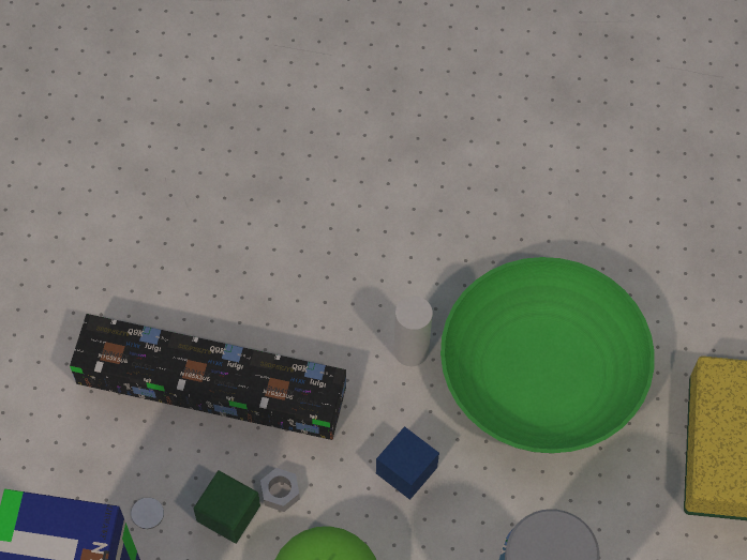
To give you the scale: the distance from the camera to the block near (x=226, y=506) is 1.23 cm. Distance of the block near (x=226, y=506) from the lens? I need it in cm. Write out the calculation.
1.23 cm can't be right, so I'll go by the picture.
True size ≈ 3.8 cm
Edge pixels: (203, 492), (249, 520)
Apparent size = √((249 - 203)² + (520 - 492)²) = 54 px
Focal length ≈ 1750 px
Distance from the camera = focal length × true size / apparent size = 1750 × 3.8 / 54 = 123.1 cm
